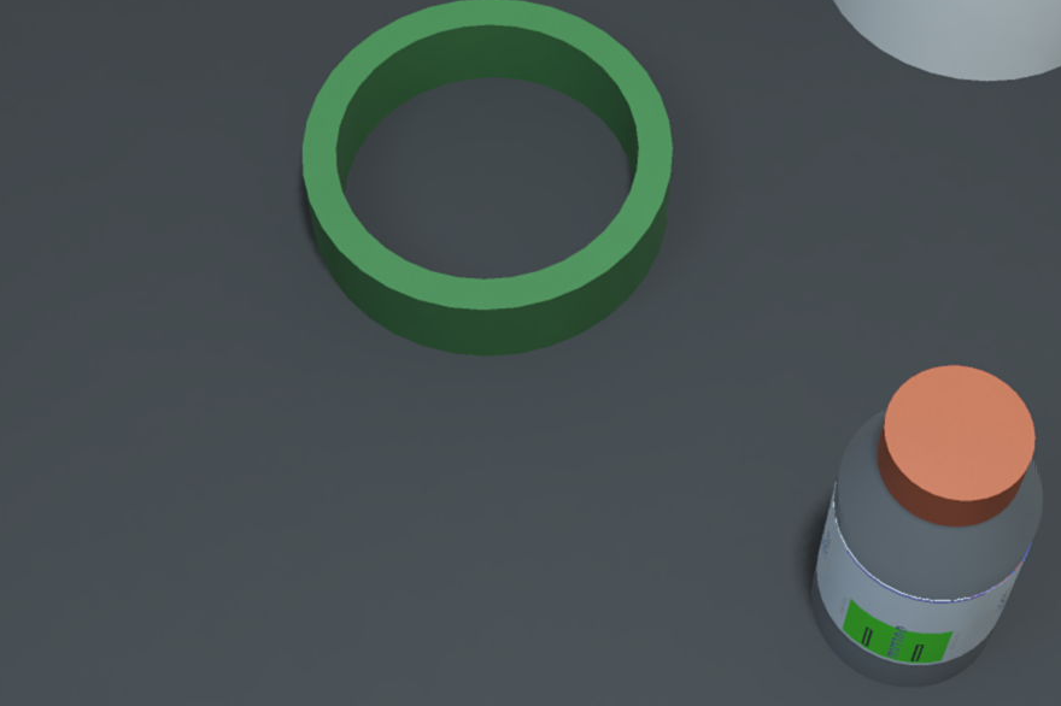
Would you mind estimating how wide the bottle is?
1.6 inches.

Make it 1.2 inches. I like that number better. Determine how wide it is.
1.6 inches.

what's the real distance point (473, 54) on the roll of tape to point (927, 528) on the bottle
7.9 inches.

